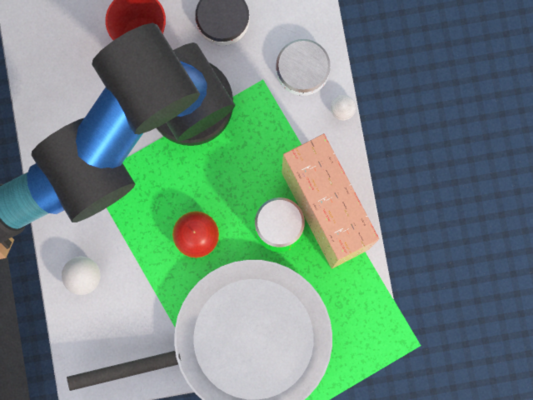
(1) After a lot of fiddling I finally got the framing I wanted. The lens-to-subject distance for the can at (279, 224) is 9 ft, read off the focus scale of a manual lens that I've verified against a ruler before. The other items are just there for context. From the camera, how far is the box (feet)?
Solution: 8.6 ft
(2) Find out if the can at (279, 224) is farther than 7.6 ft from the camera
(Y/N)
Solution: Y
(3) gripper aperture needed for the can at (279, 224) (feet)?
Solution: 0.3 ft
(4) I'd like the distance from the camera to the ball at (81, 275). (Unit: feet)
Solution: 9.2 ft
